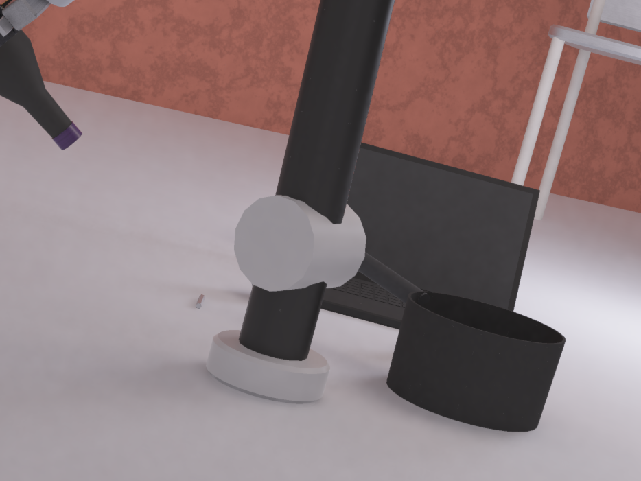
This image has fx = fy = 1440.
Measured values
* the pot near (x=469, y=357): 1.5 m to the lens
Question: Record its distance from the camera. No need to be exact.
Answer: 1.5 m.

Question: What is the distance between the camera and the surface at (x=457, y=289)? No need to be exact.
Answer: Roughly 2.1 m.

